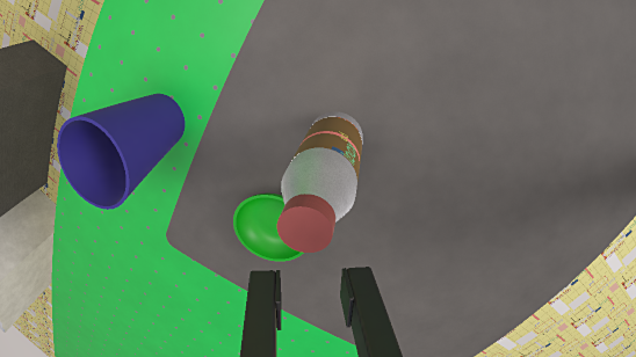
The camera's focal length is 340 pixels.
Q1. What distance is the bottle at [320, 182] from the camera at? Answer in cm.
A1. 19.3cm or so.

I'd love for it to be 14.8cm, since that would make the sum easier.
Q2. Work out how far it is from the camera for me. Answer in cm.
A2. Close to 19.3cm.

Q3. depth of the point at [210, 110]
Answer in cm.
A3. Its depth is about 31.1cm.

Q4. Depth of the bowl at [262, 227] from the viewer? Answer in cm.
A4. Its depth is about 35.7cm.

